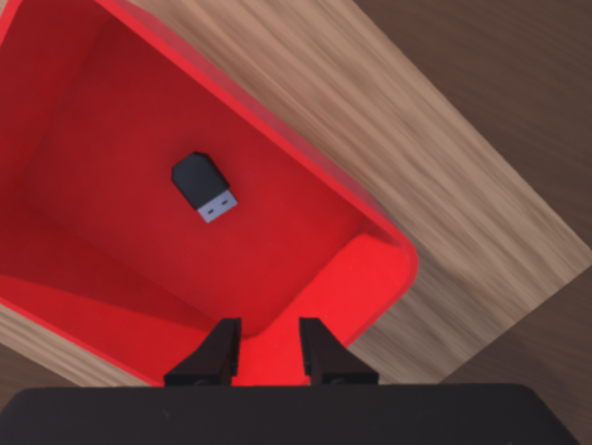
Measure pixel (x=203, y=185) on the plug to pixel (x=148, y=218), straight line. Estimated: 4.9 centimetres.
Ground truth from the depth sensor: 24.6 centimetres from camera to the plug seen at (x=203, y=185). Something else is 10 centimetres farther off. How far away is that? Going by the figure you gave, it's 34.6 centimetres.
